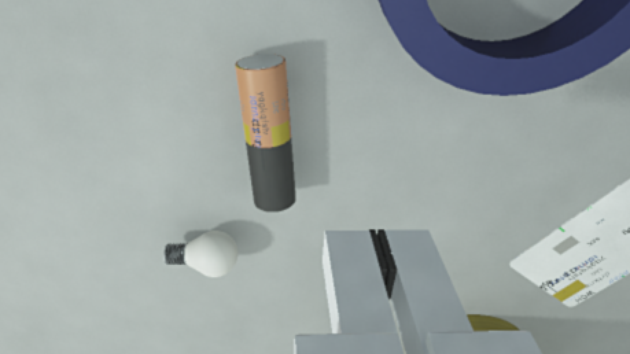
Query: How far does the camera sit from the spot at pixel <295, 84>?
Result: The spot at pixel <295, 84> sits 7.8 inches from the camera.
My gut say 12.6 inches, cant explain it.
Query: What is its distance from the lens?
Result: In camera coordinates, the spot at pixel <295, 84> has a depth of 7.8 inches.
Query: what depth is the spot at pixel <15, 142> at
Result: The camera sees the spot at pixel <15, 142> at a depth of 8.5 inches.
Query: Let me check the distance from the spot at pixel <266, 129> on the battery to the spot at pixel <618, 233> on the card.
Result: Measured point to point, the spot at pixel <266, 129> on the battery and the spot at pixel <618, 233> on the card are 7.5 inches apart.
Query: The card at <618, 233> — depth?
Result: Along the camera's viewing axis, the card at <618, 233> is 9.5 inches out.
